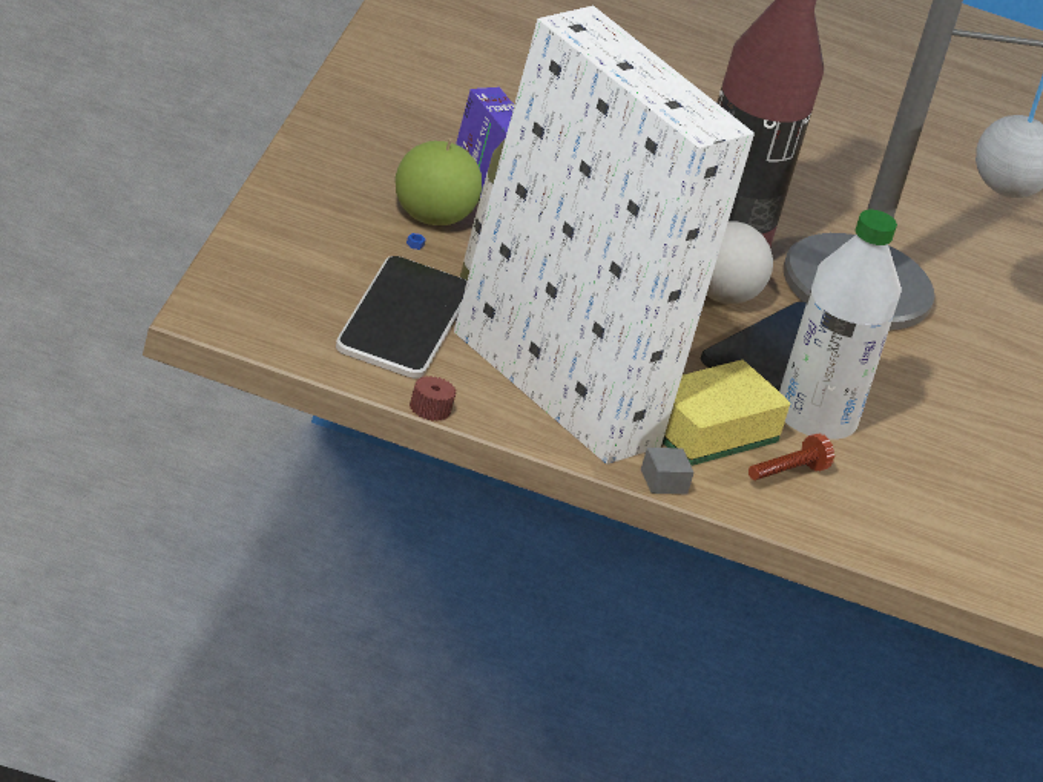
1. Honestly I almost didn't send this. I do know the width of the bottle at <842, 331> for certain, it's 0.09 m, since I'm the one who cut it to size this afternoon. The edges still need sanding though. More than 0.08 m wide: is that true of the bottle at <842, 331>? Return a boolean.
True
